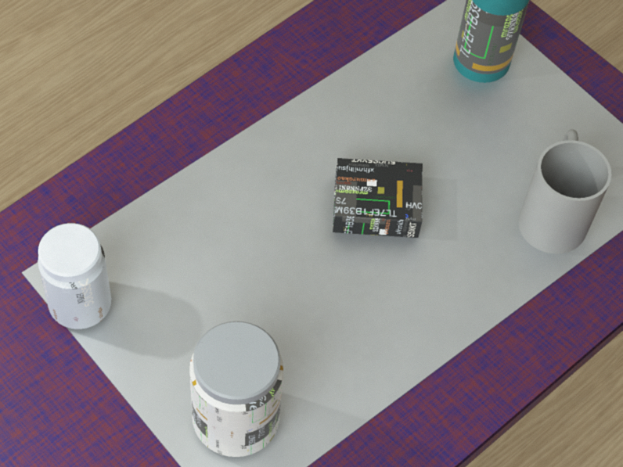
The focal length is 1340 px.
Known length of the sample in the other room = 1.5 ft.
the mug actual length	0.4 ft
